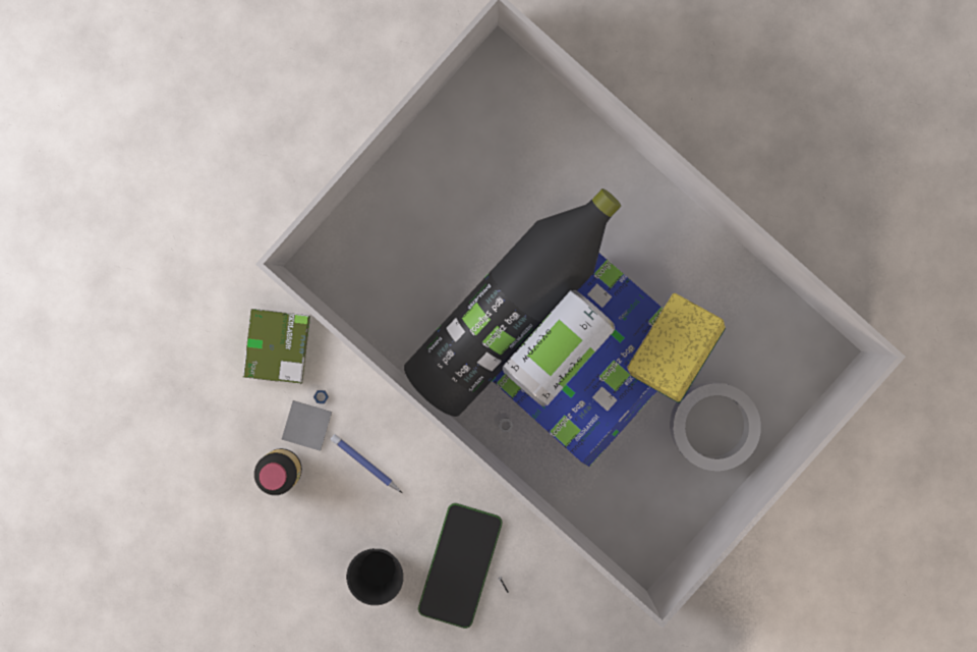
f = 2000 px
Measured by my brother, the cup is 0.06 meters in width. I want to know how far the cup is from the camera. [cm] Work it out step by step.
Actual size = 6.0 cm (given)
Edges: (354, 556), (394, 596)
Apparent size = √((394 − 354)² + (596 − 556)²) = 57 px
Depth = focal length × actual size / apparent size = 2000 × 6.0 / 57 = 210.5 cm
